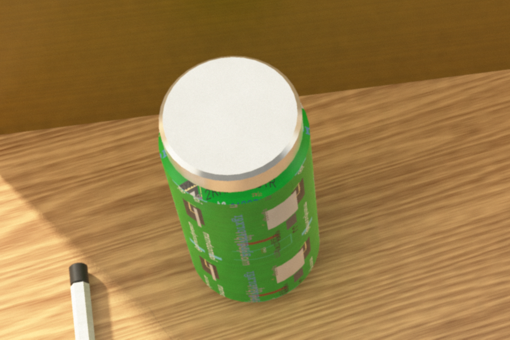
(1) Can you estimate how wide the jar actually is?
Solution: Approximately 6.8 cm
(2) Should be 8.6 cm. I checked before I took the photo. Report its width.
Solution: 8.6 cm
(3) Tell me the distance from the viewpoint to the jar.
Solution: Approximately 74.6 cm
